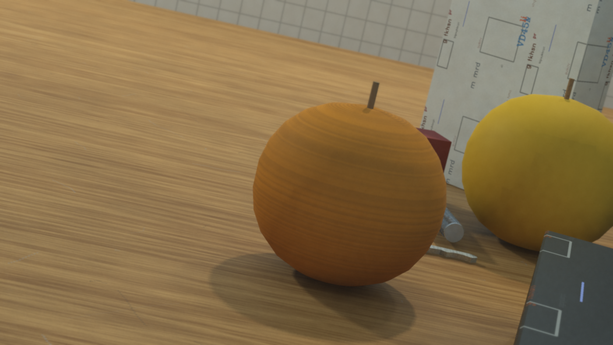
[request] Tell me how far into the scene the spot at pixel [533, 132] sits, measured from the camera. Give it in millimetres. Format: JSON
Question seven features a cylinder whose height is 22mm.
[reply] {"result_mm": 553}
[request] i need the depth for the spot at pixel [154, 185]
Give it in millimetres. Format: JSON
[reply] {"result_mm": 544}
